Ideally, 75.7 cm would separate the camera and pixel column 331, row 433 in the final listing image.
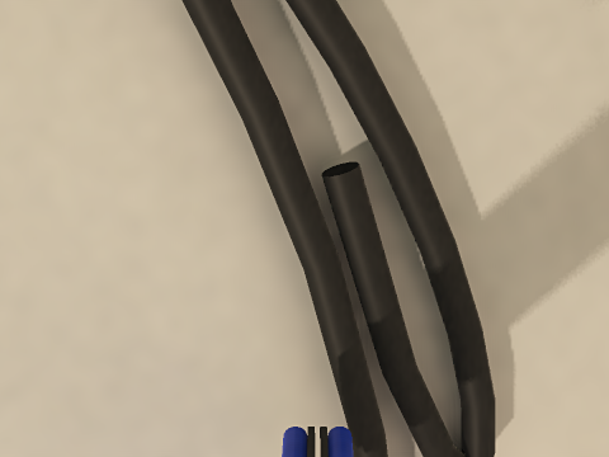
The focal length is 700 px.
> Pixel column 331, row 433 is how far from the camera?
11.2 cm.
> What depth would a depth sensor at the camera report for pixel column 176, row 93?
11.1 cm.
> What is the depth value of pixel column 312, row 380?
13.1 cm.
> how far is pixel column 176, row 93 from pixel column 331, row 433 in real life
6 cm.
